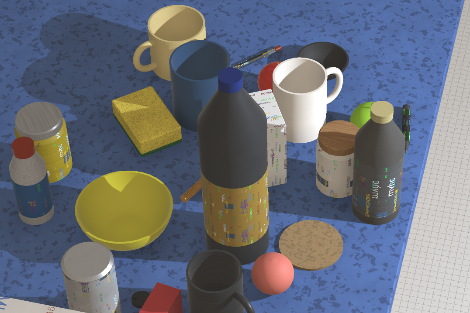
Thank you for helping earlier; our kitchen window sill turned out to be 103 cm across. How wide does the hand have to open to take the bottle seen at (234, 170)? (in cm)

Approximately 9 cm.

